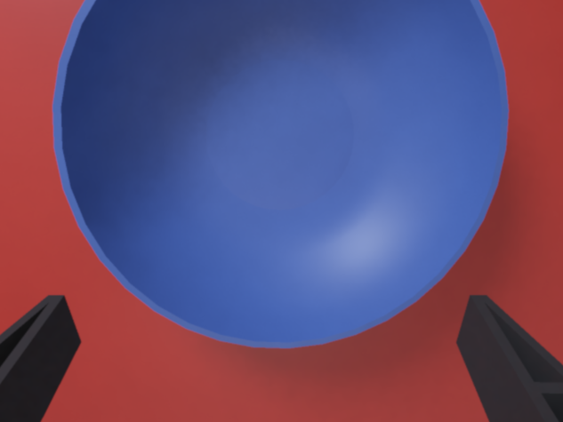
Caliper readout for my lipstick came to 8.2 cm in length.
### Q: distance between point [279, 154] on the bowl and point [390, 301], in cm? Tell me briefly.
It comes to 9 cm.

